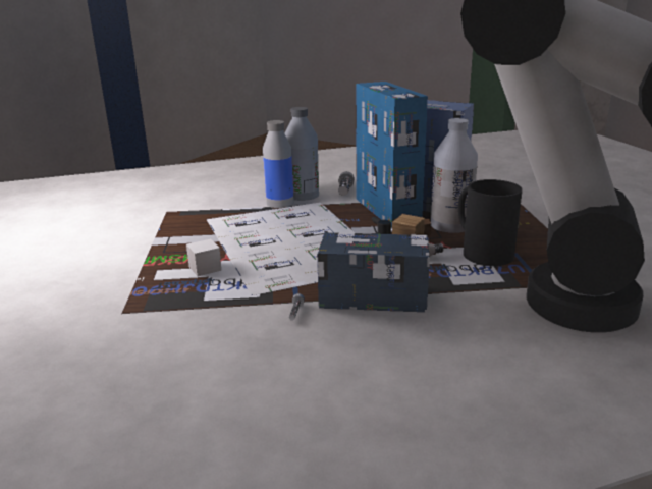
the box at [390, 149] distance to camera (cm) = 96.1
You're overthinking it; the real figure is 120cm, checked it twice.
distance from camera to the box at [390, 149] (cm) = 120
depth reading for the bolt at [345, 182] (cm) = 144.3
